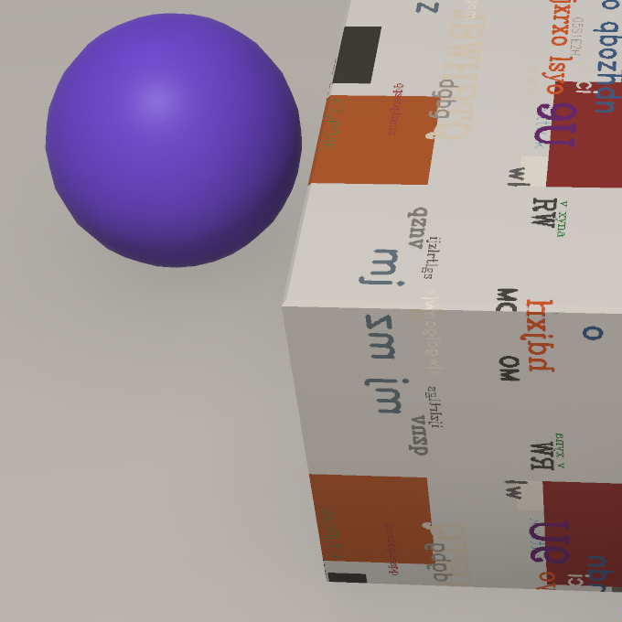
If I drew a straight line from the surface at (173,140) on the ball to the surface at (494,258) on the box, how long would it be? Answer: 10.5 cm
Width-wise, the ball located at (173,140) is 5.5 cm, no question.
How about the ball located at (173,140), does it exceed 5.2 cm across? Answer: yes
